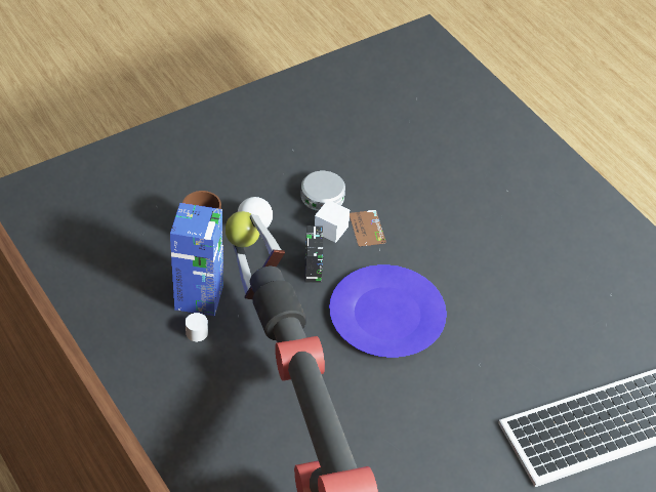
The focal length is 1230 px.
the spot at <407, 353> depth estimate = 215 centimeters
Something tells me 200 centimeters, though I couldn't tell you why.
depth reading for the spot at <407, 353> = 215 centimeters
